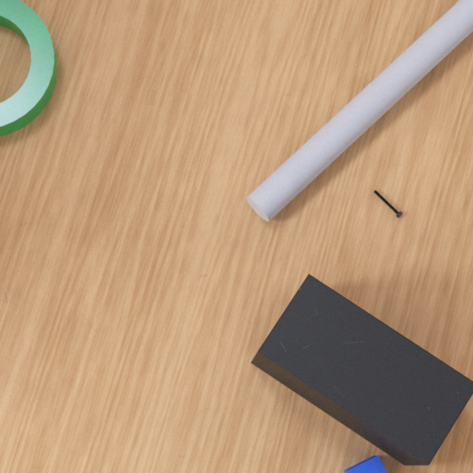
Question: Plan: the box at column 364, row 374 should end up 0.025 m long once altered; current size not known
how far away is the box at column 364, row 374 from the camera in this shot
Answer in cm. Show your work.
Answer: Actual span ~ 13.5 cm
Edges: (279, 319), (450, 430)
Apparent span = sqrt((450 - 279)**2 + (430 - 319)**2) = 204 px
Focal length ~ 1170 px
Distance = focal length * actual span / apparent span = 1170 * 13.5 / 204 = 77.4 cm
